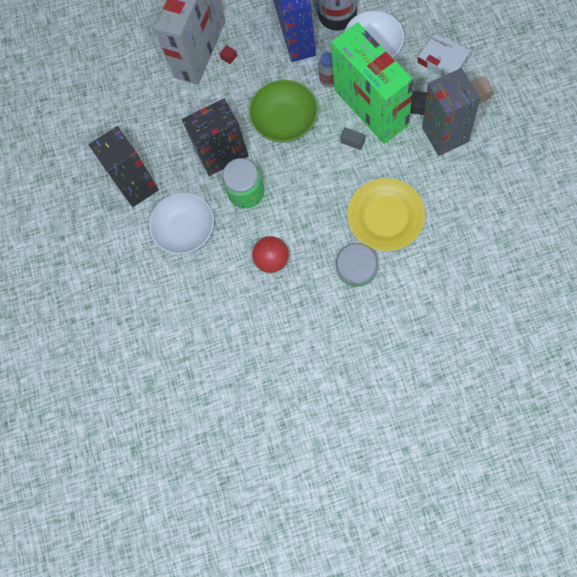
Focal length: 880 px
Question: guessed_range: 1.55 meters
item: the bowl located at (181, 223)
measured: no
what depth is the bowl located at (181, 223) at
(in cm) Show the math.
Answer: Real size ≈ 13.2 cm
Edge pixels: (158, 246), (203, 200)
Size in the image = √((203 - 158)² + (246 - 200)²) = 64 px
Distance from the camera = focal length · real size / size in the image = 880 · 13.2 / 64 = 181.5 cm
